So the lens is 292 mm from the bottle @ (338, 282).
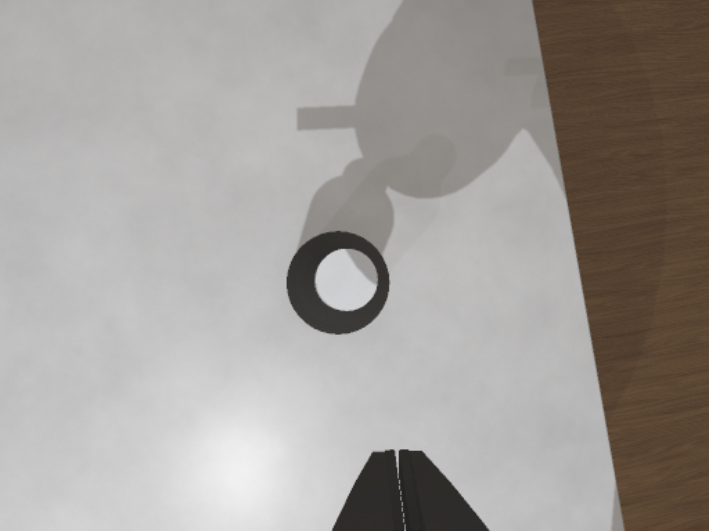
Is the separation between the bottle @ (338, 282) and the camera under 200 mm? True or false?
false
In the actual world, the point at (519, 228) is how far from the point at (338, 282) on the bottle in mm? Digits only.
262
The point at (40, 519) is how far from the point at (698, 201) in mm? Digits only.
1728
